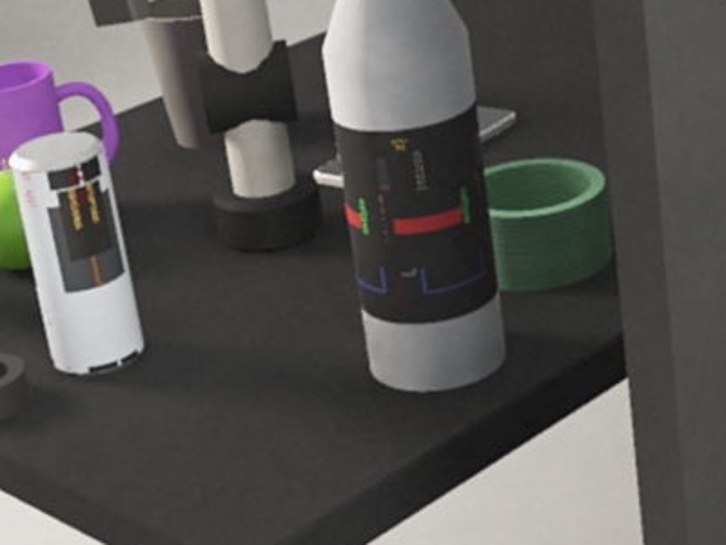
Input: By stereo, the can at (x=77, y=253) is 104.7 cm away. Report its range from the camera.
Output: 104.7 cm
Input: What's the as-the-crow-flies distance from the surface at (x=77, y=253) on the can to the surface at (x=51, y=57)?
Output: 320.6 cm
